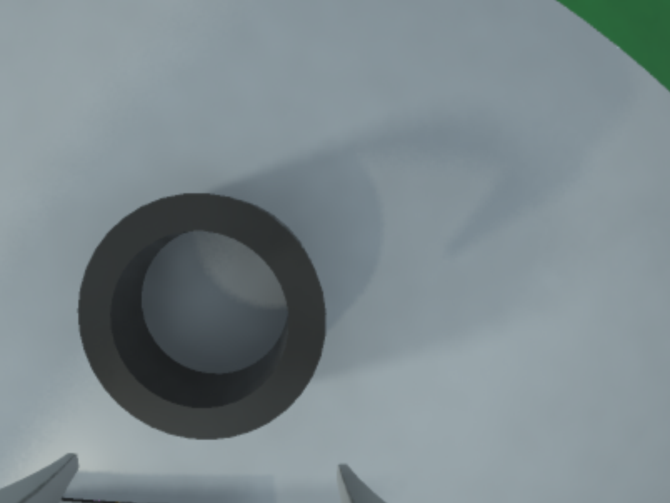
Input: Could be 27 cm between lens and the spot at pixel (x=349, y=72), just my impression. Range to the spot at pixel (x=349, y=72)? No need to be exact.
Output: 24 cm.
